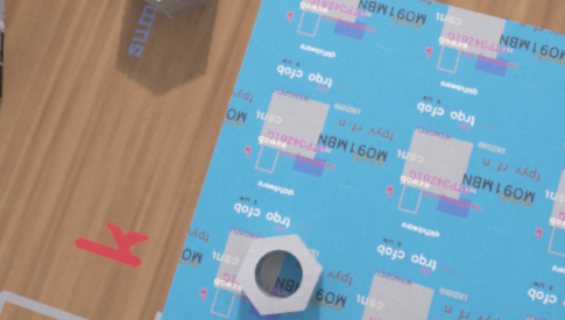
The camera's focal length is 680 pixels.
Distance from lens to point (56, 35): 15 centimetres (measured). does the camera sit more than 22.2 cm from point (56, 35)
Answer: no
